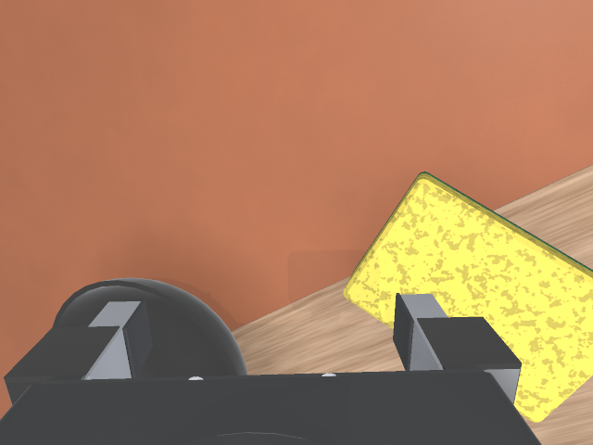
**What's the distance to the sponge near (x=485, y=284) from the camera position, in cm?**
16.1

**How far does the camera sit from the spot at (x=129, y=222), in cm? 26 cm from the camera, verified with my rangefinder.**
26

